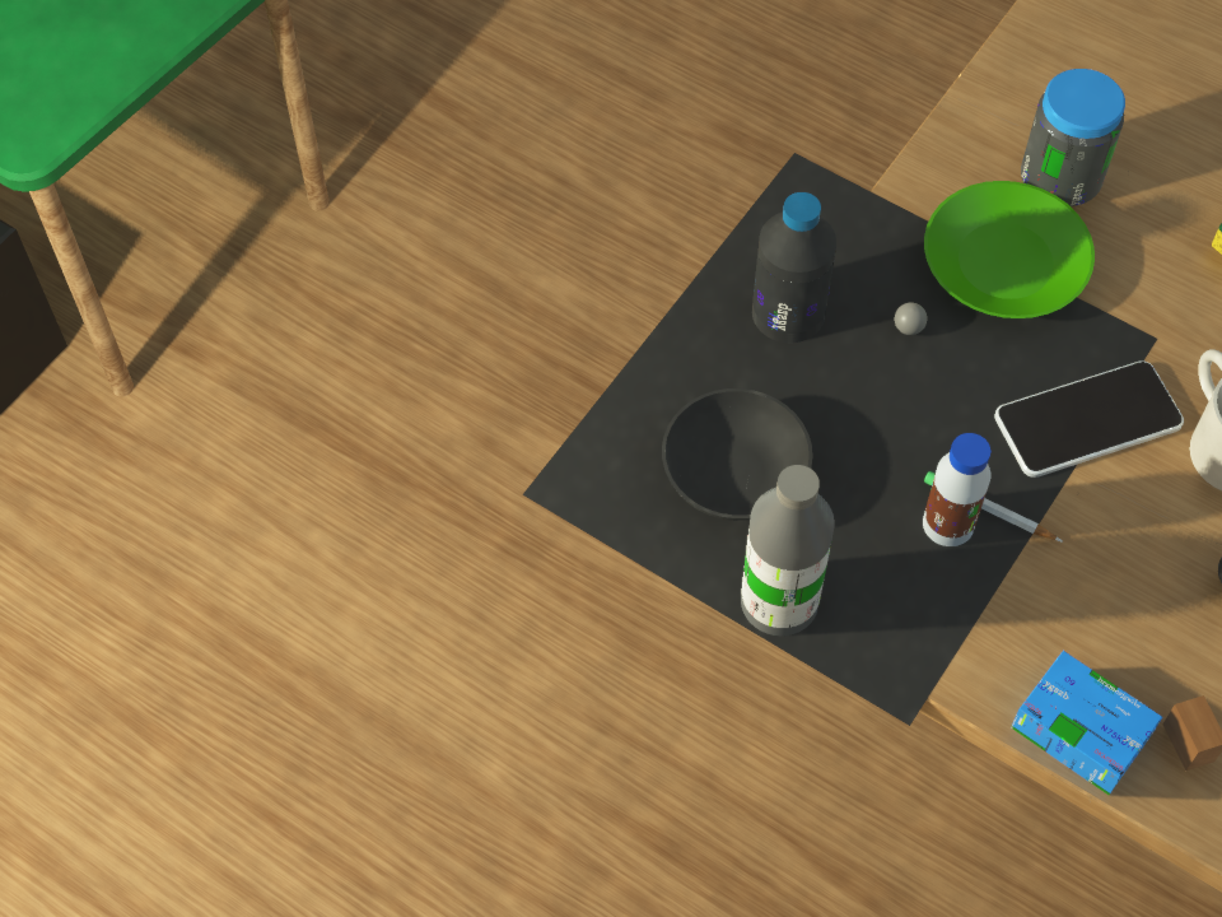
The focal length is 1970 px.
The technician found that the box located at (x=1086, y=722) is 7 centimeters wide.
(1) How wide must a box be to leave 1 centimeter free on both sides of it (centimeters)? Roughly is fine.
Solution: Going by the figure you gave, it's 9 centimeters.
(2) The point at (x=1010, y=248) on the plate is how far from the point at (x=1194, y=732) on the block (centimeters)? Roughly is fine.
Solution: 38 centimeters
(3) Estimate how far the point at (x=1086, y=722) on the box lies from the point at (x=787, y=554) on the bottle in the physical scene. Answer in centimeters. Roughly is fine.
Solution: I get 21 centimeters.
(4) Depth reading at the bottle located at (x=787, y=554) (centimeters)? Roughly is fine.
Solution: The depth is 115 centimeters.
